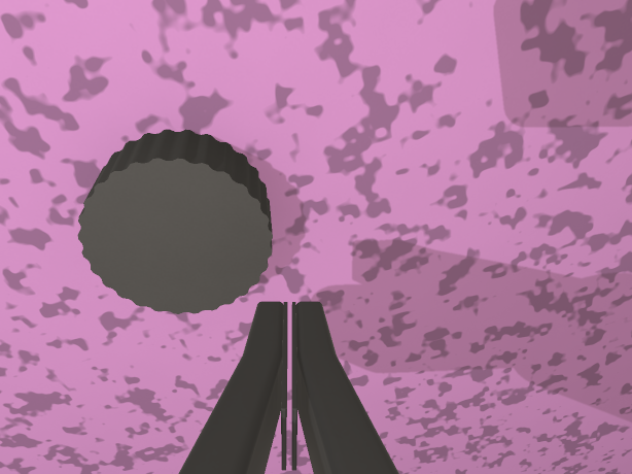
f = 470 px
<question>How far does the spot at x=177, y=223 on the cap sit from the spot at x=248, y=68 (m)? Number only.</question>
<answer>0.049</answer>
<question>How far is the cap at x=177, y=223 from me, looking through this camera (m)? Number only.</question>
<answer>0.137</answer>
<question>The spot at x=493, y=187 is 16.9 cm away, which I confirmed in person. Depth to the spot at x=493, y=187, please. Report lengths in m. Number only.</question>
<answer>0.169</answer>
